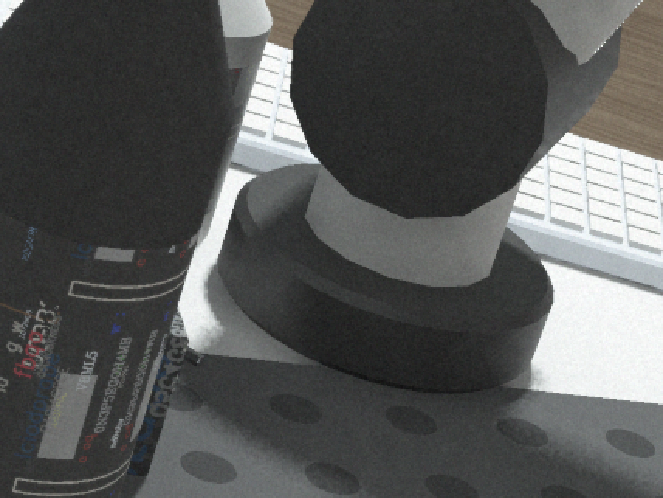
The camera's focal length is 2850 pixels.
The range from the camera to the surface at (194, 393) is 108.4 cm.
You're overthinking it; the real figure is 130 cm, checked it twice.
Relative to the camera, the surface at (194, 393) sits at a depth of 130 cm.
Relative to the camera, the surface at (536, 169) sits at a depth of 161.8 cm.
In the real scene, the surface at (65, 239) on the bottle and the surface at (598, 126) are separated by 367.1 cm, point to point.
